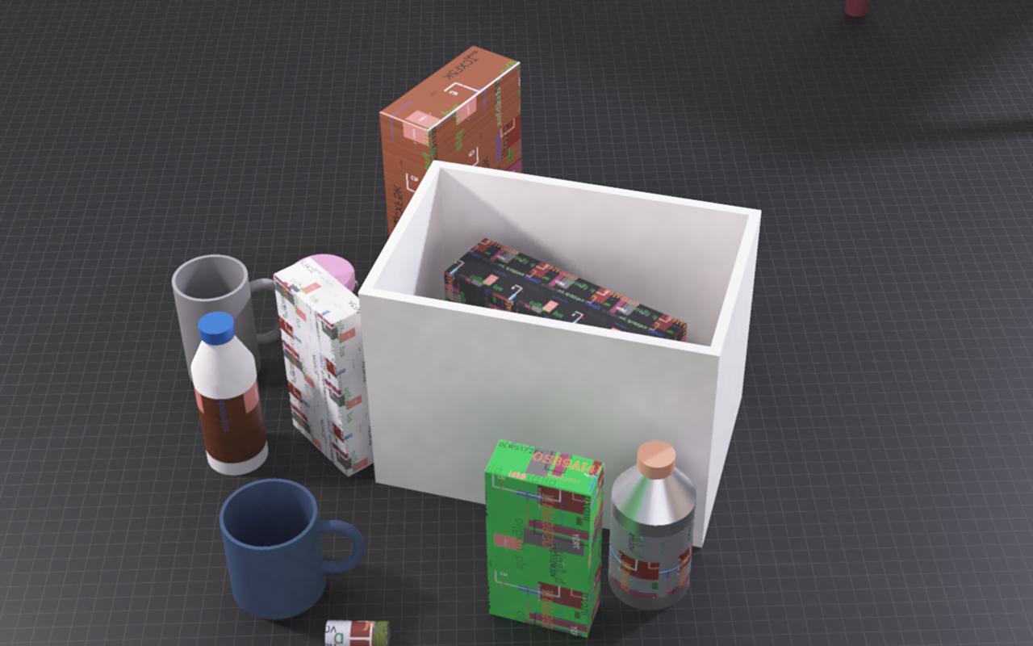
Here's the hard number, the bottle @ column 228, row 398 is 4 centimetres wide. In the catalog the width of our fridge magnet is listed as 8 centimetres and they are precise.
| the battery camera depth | 96 centimetres |
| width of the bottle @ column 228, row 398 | 4 centimetres |
